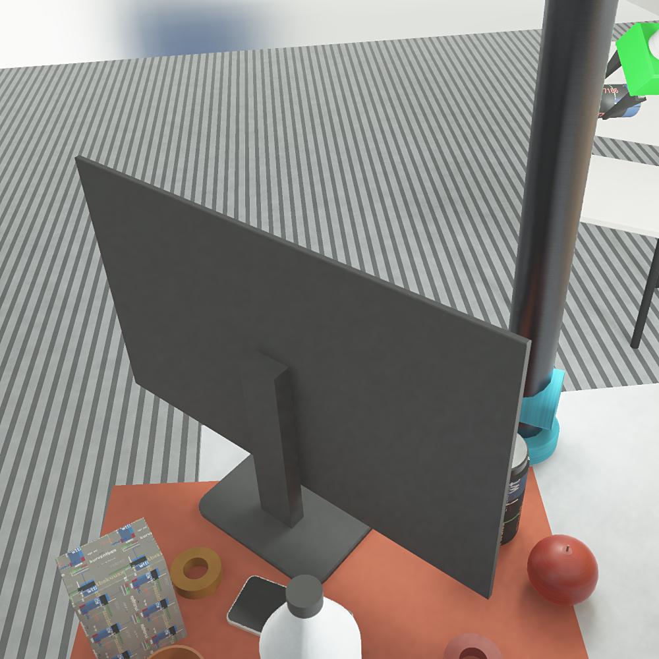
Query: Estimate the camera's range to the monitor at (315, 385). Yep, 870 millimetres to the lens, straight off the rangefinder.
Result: 870 millimetres
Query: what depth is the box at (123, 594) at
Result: approximately 833 millimetres
